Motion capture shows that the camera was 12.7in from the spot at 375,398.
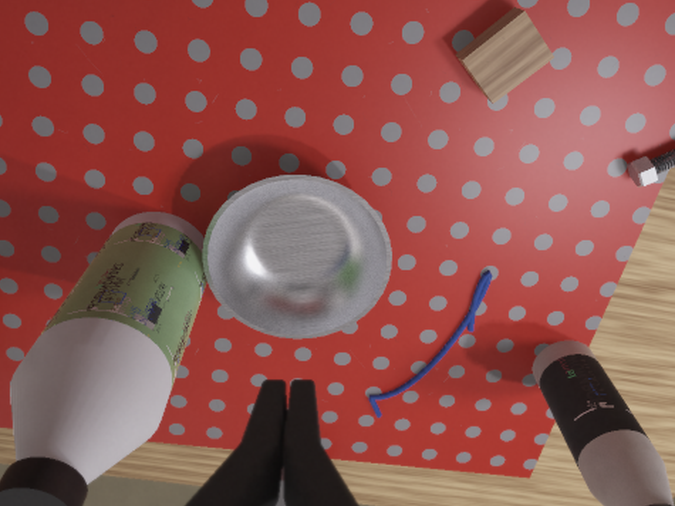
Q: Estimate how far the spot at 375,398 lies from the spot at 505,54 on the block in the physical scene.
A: About 7.6in.
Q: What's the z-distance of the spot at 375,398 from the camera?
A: 12.7in.
